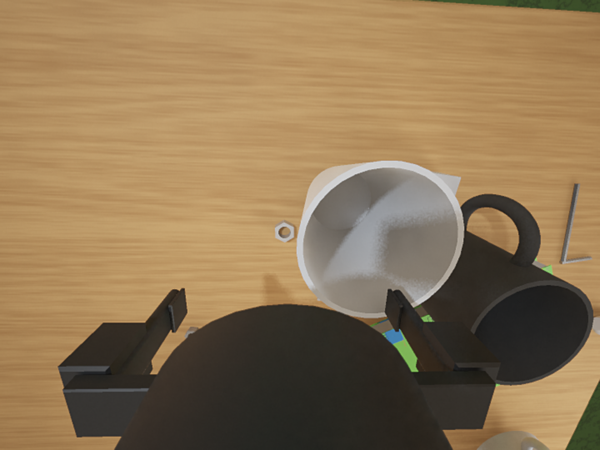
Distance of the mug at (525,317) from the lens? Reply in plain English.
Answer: The range from the camera to the mug at (525,317) is 7.7 inches.
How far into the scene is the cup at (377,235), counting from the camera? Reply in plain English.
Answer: Seen from the camera, the cup at (377,235) lies at a depth of 8.1 inches.
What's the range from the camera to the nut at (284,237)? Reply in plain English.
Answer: In camera coordinates, the nut at (284,237) has a depth of 9.4 inches.
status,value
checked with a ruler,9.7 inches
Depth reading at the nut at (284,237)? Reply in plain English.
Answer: The range from the camera to the nut at (284,237) is 9.7 inches.
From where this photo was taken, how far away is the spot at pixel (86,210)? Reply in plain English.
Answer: Along the camera's viewing axis, the spot at pixel (86,210) is 9.3 inches out.
